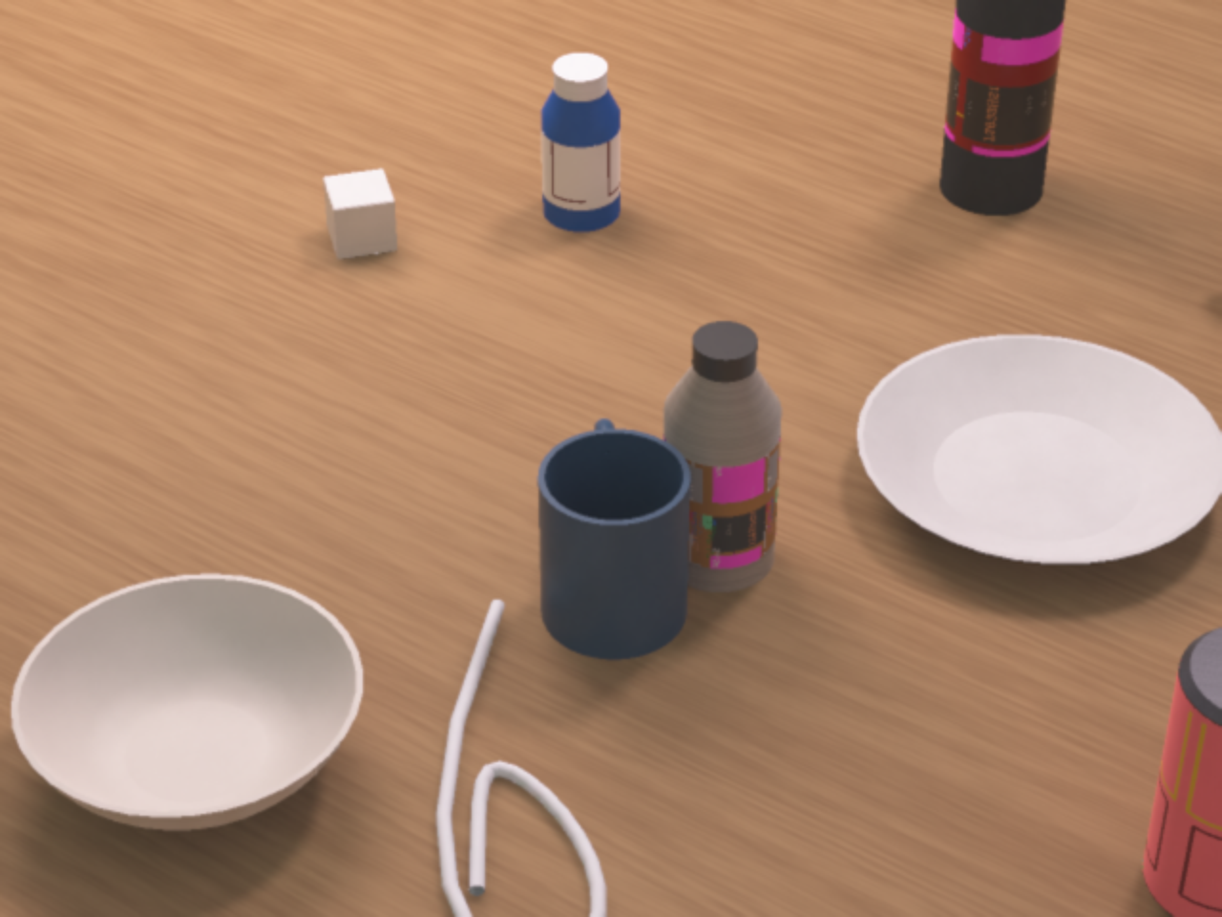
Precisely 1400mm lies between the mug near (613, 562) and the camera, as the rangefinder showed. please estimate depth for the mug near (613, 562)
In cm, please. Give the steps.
Distance from the camera ~ 140.0 cm (from the question)
There's nothing to calculate: the depth is 140.0 cm.
